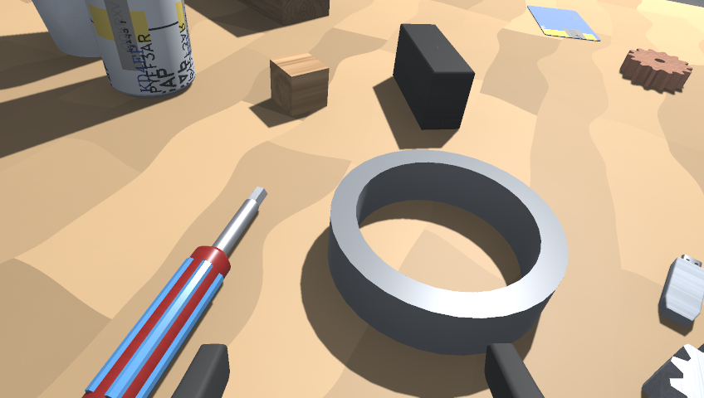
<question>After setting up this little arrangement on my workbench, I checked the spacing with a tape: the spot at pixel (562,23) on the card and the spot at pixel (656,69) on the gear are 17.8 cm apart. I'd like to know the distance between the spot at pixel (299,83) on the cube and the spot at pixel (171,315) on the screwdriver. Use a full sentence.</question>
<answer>From the spot at pixel (299,83) on the cube to the spot at pixel (171,315) on the screwdriver it is 22.1 cm.</answer>
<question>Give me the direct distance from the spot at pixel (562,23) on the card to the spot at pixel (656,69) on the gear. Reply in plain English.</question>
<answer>Straight-line distance, the spot at pixel (562,23) on the card to the spot at pixel (656,69) on the gear: 17.8 cm.</answer>
